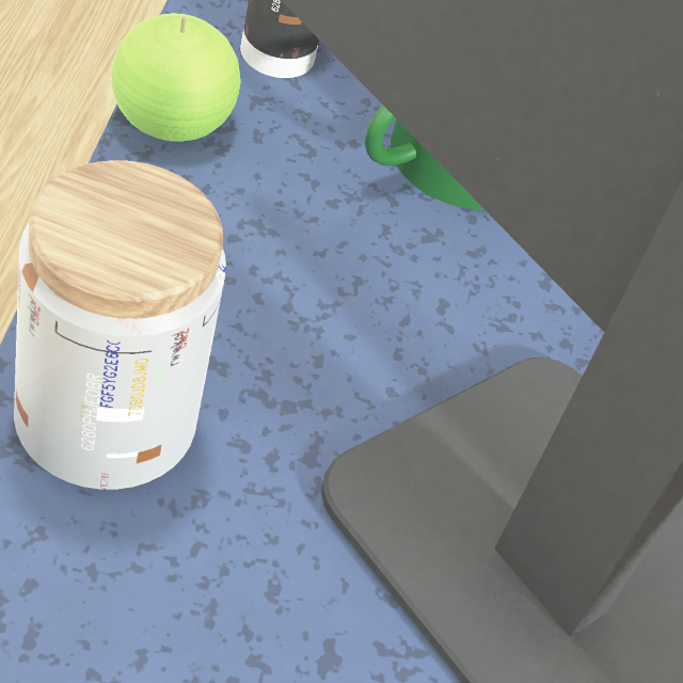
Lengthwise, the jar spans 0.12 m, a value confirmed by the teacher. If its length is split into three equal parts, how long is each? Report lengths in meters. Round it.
0.04 m
